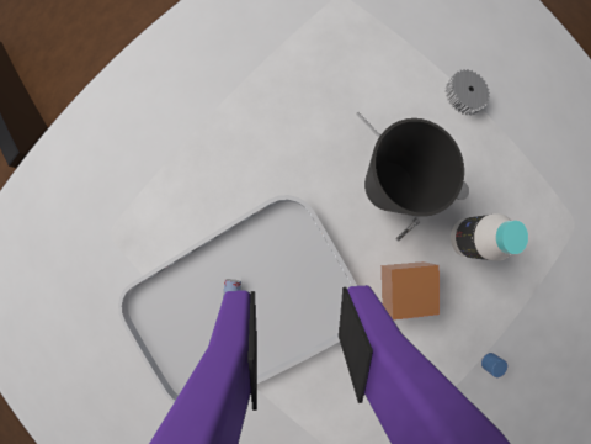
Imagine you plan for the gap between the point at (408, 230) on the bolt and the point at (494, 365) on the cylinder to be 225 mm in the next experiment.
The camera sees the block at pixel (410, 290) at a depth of 329 mm.
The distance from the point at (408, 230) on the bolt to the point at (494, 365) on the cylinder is 193 mm.
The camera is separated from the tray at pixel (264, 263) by 382 mm.
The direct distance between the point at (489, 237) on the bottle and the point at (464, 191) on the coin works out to 98 mm.
